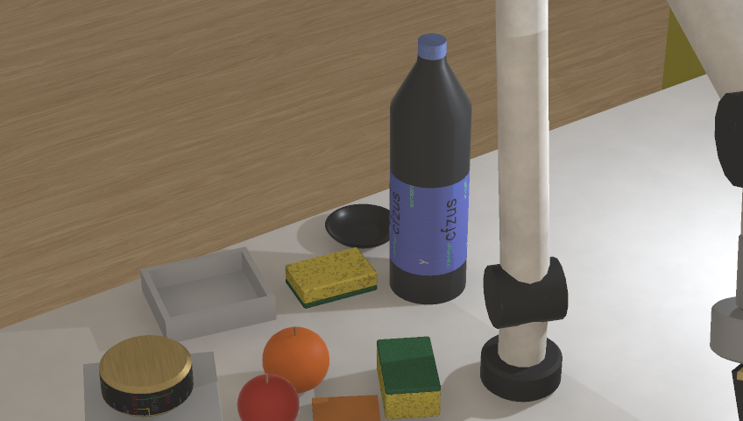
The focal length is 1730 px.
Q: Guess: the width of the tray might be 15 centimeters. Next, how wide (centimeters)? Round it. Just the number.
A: 13
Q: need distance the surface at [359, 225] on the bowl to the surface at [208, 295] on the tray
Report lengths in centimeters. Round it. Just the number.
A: 22
